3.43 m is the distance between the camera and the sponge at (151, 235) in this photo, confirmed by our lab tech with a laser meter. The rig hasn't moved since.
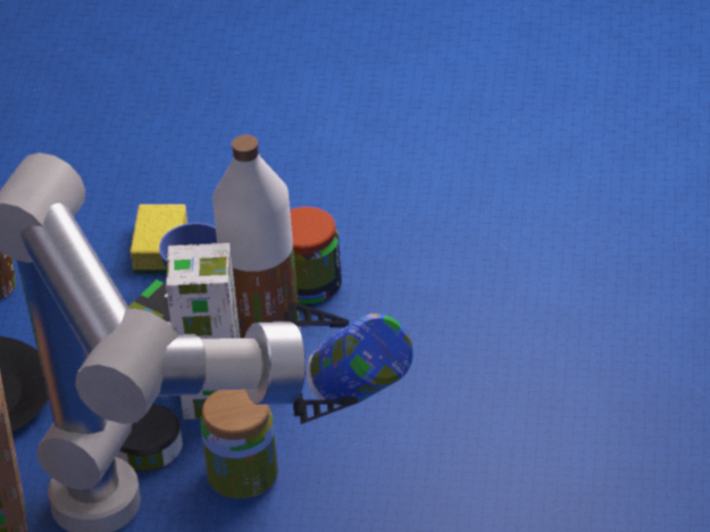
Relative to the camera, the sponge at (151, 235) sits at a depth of 3.43 m.
